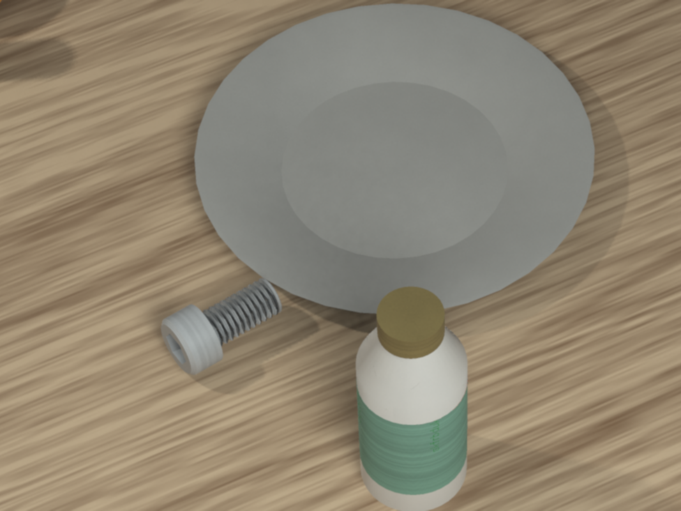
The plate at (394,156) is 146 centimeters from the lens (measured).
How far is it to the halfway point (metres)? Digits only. 0.73
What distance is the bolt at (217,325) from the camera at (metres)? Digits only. 1.38
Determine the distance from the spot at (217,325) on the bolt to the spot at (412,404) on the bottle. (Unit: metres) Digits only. 0.15
